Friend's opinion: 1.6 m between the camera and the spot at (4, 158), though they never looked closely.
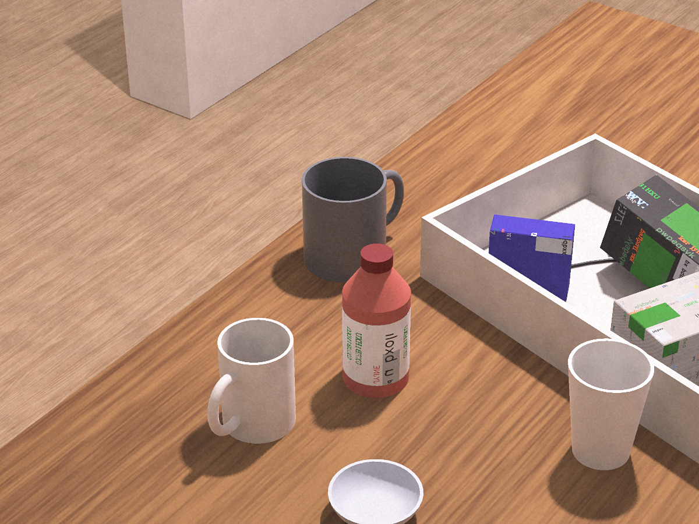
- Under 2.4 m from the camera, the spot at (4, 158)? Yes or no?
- no
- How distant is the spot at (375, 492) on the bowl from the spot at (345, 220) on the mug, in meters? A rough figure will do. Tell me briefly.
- About 0.3 m apart.
